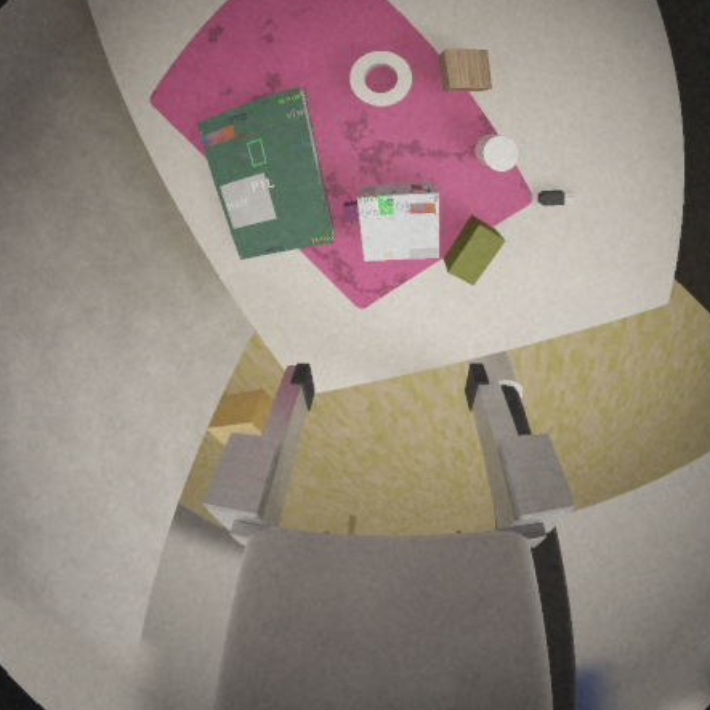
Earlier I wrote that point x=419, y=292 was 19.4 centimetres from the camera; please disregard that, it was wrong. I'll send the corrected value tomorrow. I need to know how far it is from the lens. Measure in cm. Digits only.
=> 38.5
